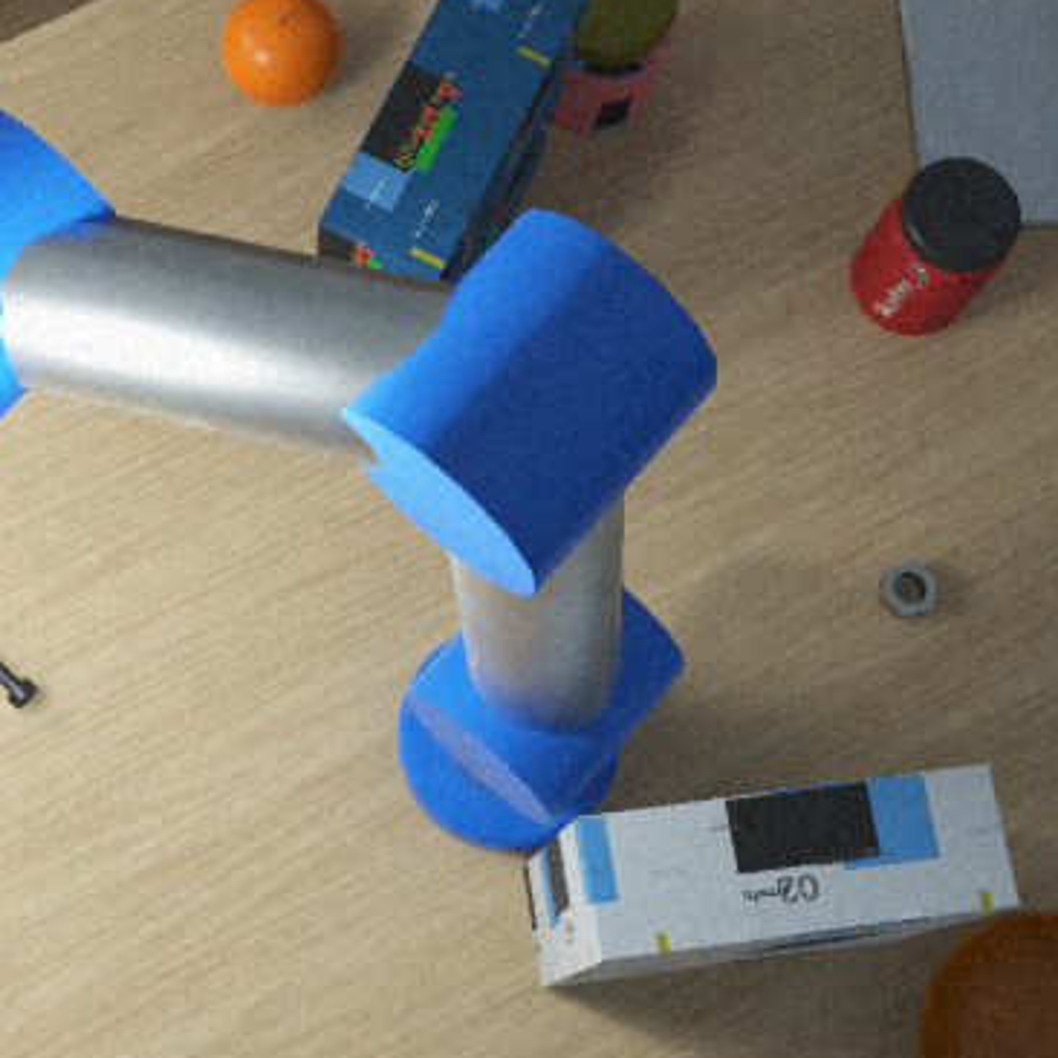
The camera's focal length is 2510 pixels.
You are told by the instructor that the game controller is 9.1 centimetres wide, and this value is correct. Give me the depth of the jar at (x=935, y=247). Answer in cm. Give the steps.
True span ≈ 5.9 cm
Edge pixels: (888, 207), (980, 286)
Span in pixels = √((980 - 888)² + (286 - 207)²) = 121 px
Depth = focal length · true span / span in pixels = 2510 · 5.9 / 121 = 122.4 cm
